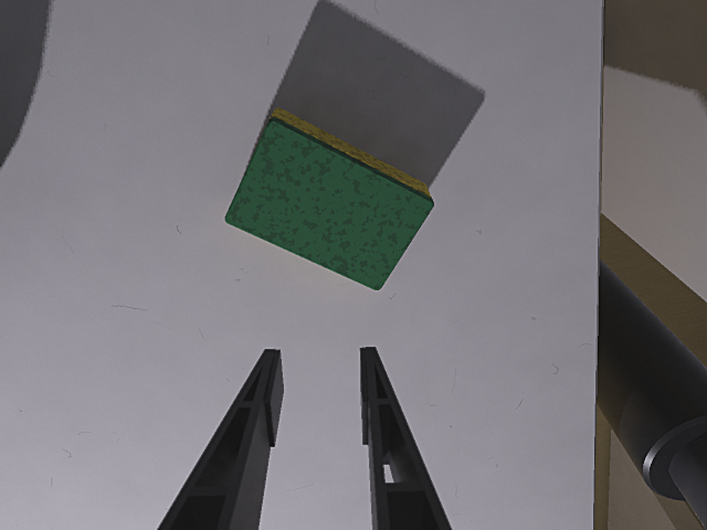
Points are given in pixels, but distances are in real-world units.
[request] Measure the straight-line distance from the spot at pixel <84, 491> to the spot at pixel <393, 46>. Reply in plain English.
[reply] I'd say 39.5 centimetres.
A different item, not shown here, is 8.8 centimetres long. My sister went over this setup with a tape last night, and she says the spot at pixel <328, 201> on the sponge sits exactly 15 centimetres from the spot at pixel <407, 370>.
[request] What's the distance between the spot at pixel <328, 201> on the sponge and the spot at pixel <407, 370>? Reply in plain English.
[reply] 15 centimetres
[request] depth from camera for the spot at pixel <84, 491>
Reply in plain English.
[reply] The camera is 41.6 centimetres from the spot at pixel <84, 491>.
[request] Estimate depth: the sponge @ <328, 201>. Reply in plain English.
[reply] The camera is 27.5 centimetres from the sponge @ <328, 201>.
